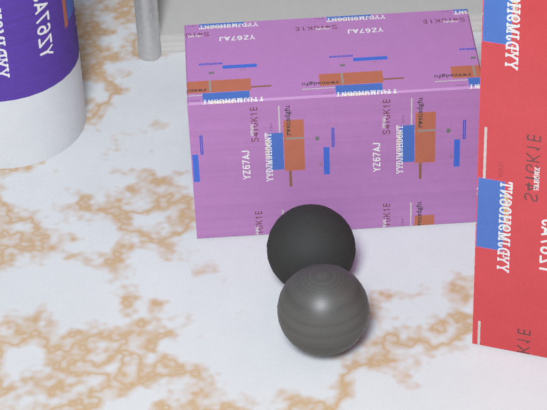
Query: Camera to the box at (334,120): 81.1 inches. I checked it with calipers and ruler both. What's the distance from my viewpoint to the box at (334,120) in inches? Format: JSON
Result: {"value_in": 81.1}
